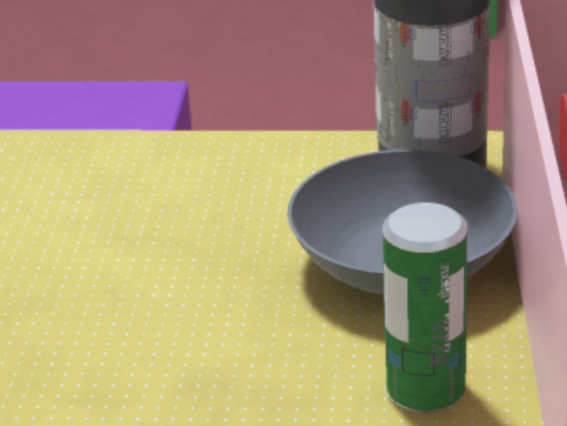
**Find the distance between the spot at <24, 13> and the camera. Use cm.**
Along the camera's viewing axis, the spot at <24, 13> is 360.9cm out.

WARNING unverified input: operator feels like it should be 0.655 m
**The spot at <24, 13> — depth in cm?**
The scene depth at the spot at <24, 13> is 360.9cm.

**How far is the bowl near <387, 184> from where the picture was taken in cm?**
The depth of the bowl near <387, 184> is 124.6cm.

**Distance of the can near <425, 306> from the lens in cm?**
The camera sees the can near <425, 306> at a depth of 100.6cm.

